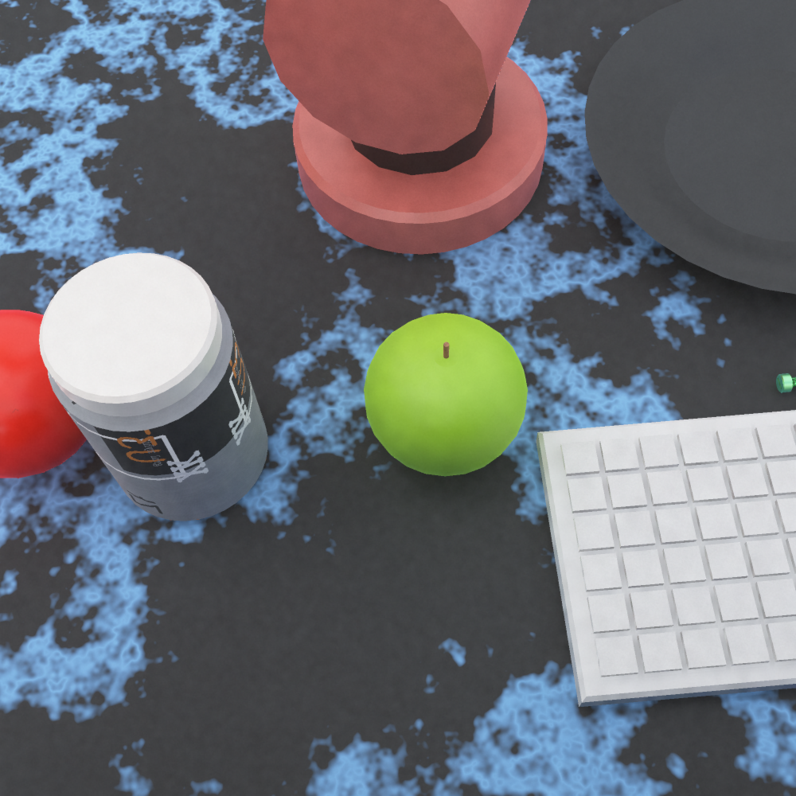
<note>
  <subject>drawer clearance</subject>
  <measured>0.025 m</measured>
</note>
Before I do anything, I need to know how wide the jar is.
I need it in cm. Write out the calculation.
Depth ≈ 40.6 cm
Edge pixels: (86, 438), (233, 333)
Size in the image = √((233 − 86)² + (438 − 333)²) = 181 px
Focal length ≈ 980 px
Actual size = depth × size in the image ÷ focal length = 40.6 × 181 ÷ 980 = 7.5 cm
